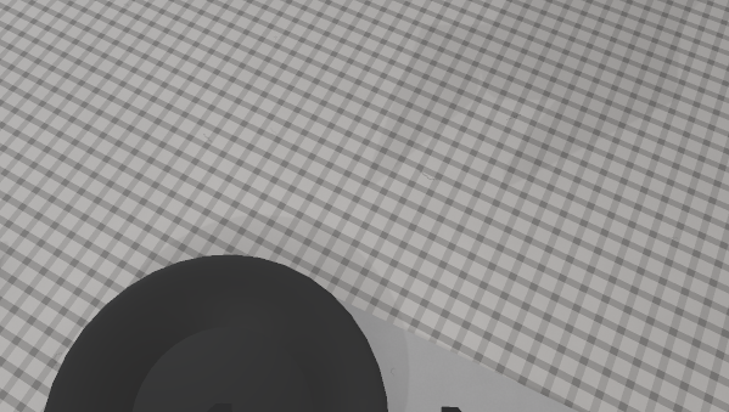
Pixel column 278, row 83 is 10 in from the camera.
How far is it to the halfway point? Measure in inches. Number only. 5
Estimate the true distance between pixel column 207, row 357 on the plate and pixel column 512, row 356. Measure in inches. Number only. 5.5
